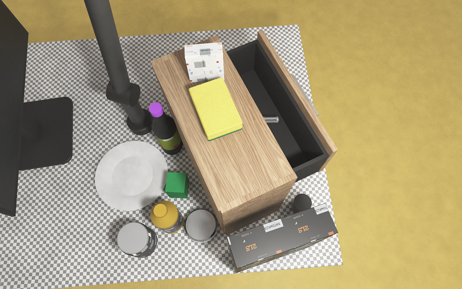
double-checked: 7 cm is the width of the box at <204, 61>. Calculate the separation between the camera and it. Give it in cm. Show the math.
Actual size = 7.0 cm (your figure)
Endpoints: (186, 63), (223, 60)
Apparent size = sqrt((223 - 186)^2 + (63 - 60)^2) = 37 px
Focal length ≈ 350 px
Depth = focal length * actual size / apparent size = 350 * 7.0 / 37 = 66.2 cm
